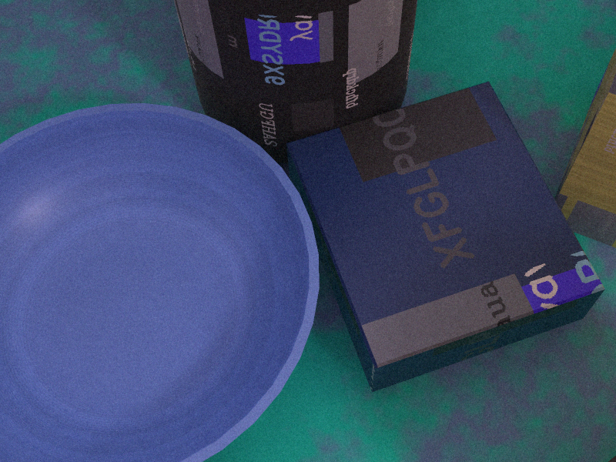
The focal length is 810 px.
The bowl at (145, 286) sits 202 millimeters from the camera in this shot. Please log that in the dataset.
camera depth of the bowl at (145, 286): 202 millimeters
